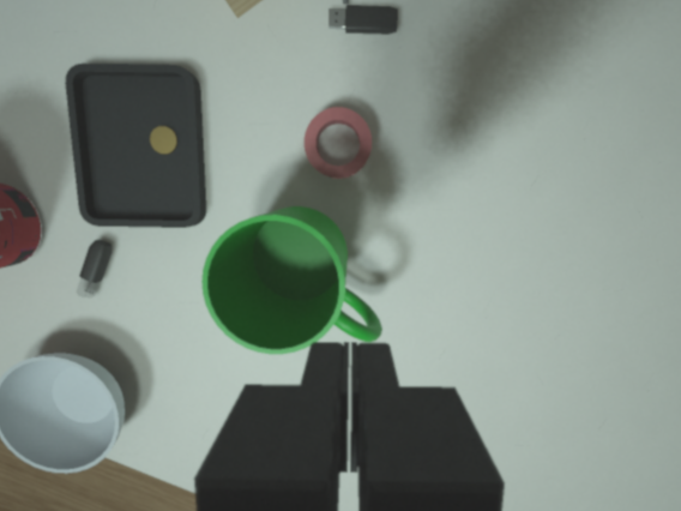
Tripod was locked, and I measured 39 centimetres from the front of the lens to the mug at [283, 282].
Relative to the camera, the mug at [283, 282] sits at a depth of 39 centimetres.
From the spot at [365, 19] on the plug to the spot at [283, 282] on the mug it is 24.9 centimetres.
